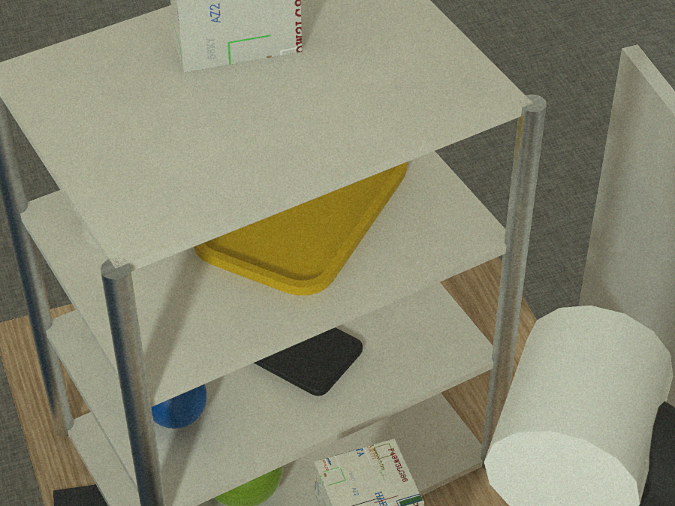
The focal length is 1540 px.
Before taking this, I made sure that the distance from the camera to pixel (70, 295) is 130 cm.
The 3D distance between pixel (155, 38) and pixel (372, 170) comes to 23.7 cm.
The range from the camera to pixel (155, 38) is 128.4 cm.
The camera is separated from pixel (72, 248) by 133.8 cm.
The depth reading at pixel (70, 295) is 130 cm.
